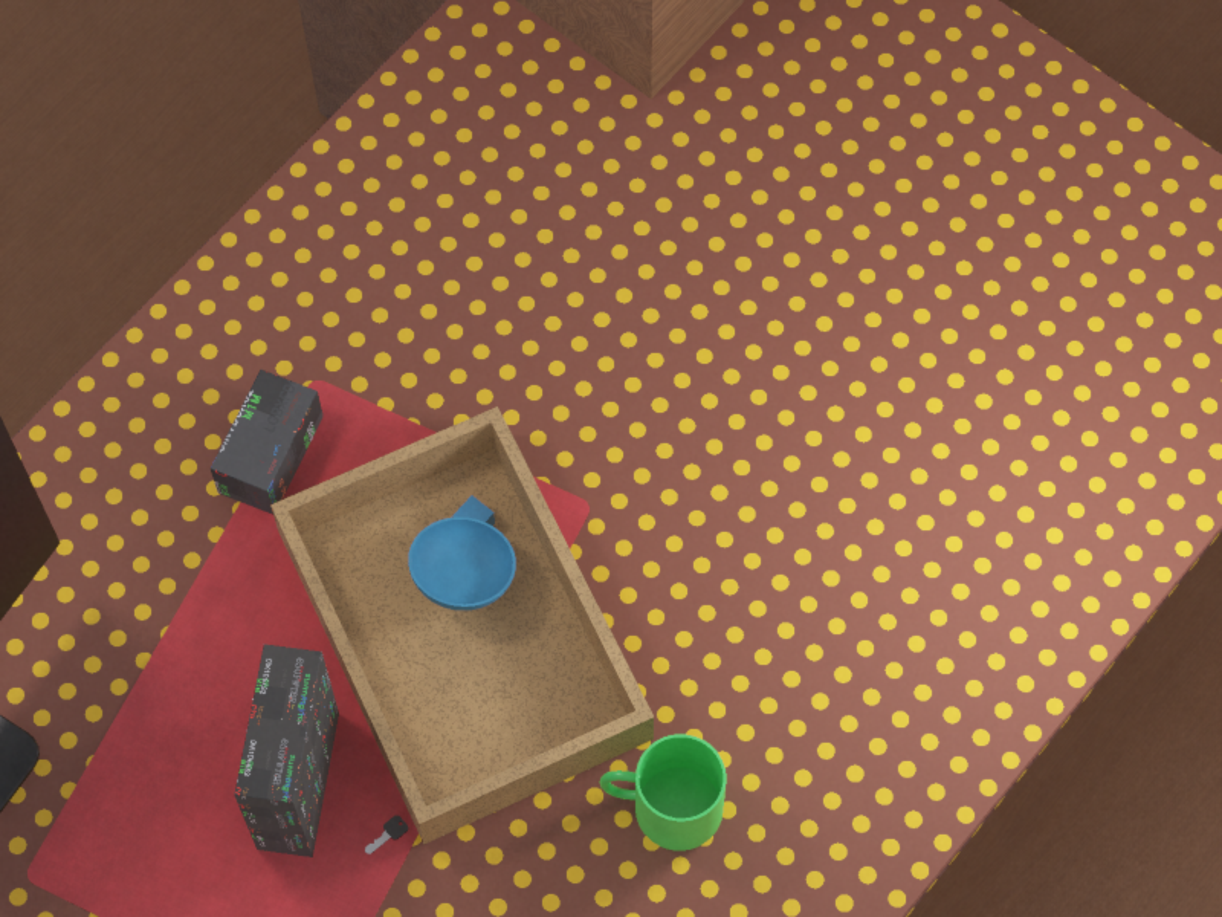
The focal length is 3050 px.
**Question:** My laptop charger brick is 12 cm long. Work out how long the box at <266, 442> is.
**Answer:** 14 cm.

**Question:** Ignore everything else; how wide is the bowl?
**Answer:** 11 cm.

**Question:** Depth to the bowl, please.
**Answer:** 320 cm.

